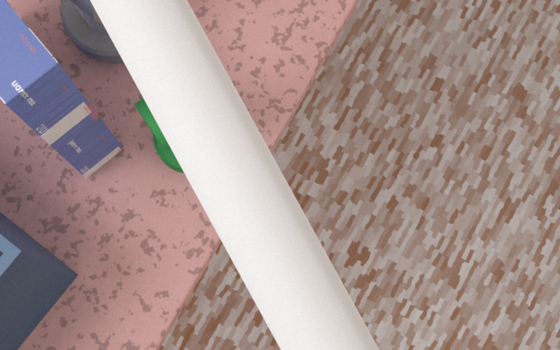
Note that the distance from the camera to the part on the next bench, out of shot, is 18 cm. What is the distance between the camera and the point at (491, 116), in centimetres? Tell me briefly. The z-distance from the camera to the point at (491, 116) is 172 cm.
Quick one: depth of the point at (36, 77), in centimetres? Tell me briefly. In camera coordinates, the point at (36, 77) has a depth of 72.3 cm.
